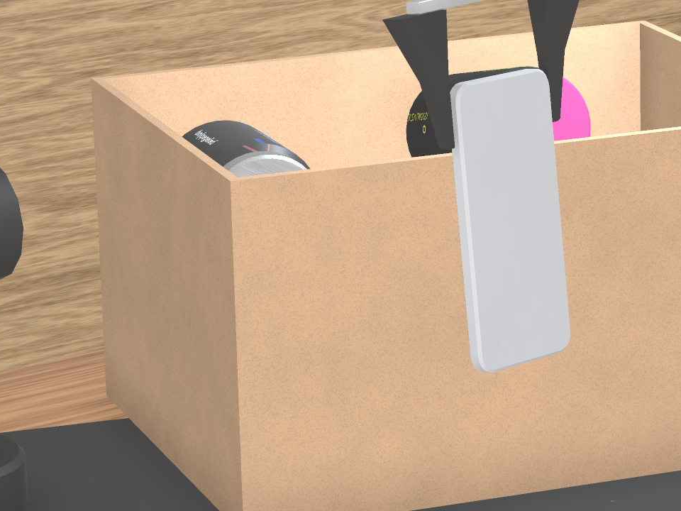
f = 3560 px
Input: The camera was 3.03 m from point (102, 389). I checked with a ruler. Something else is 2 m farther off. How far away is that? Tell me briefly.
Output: That comes to 5.03 m.
